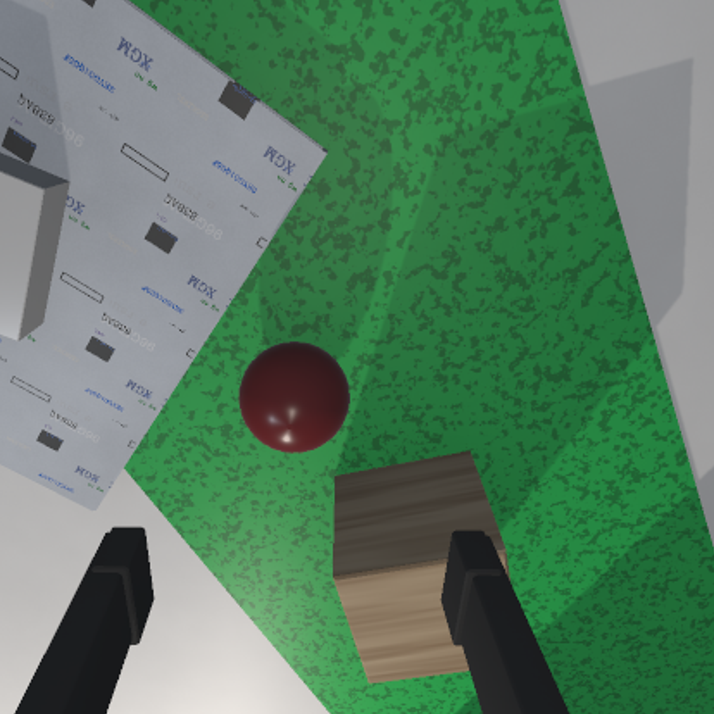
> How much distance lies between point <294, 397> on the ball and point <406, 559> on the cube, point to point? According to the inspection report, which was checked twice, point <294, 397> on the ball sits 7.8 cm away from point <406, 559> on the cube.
The Euclidean distance from point <294, 397> on the ball to point <406, 559> on the cube measures 7.8 cm.
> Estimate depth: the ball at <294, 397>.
Measured from the camera, the ball at <294, 397> is 20.3 cm away.
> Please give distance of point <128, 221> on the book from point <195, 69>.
Between point <128, 221> on the book and point <195, 69>, the distance is 5.9 cm.
